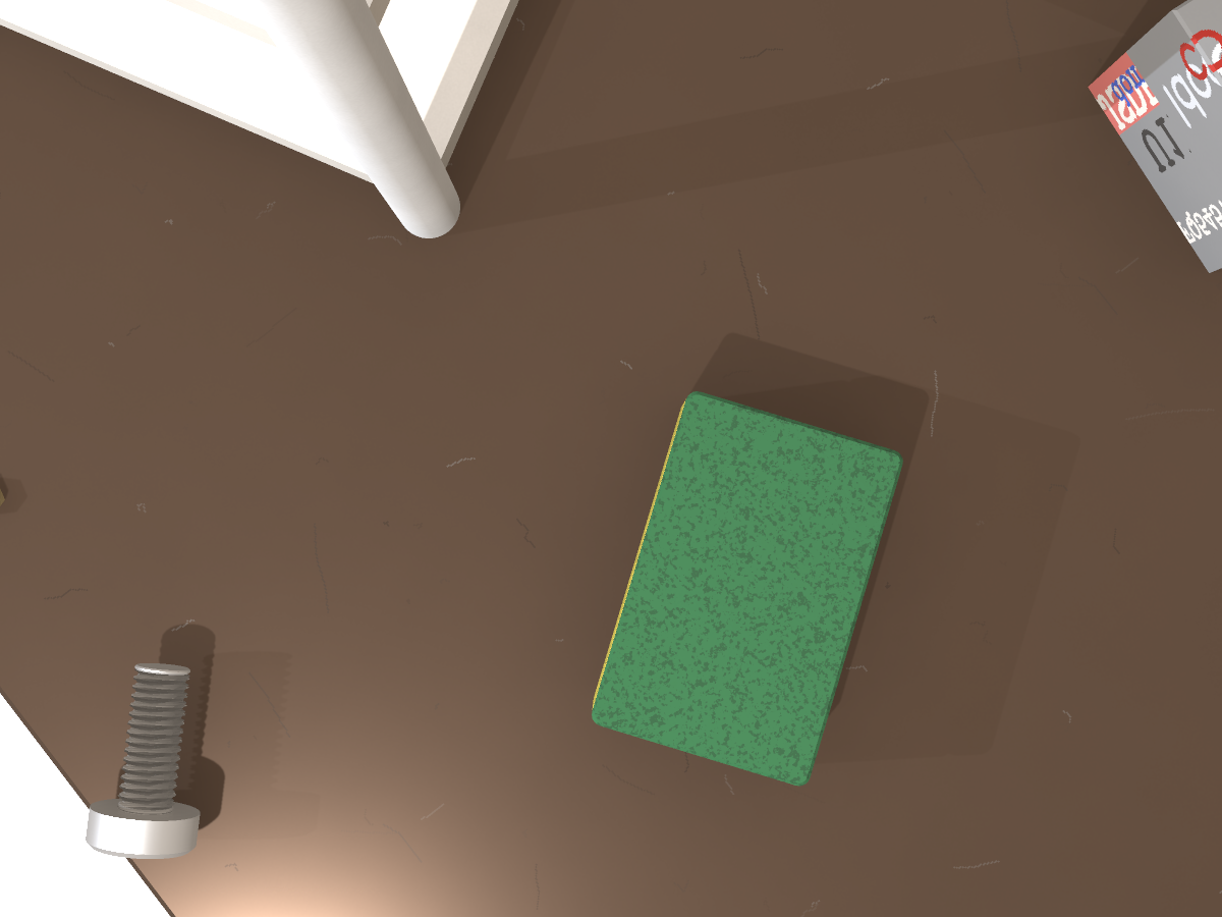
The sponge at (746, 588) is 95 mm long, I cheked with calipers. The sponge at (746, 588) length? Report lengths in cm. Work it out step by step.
Actual span = 9.5 cm (as stated)
There's nothing to calculate: the length is 9.5 cm.
